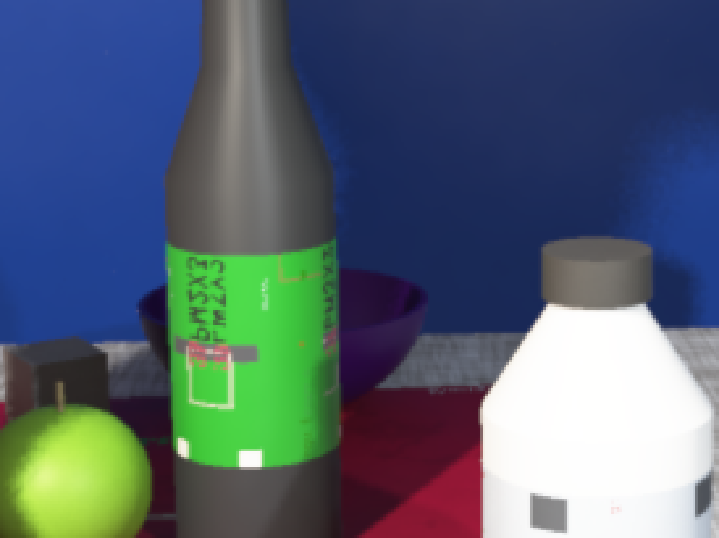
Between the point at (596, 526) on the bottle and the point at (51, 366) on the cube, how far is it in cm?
About 38.1 centimeters, straight-line.
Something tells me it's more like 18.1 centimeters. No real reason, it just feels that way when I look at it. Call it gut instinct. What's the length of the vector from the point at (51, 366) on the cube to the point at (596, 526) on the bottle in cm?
38.1 centimeters
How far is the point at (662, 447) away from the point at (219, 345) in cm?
Approximately 21 centimeters.
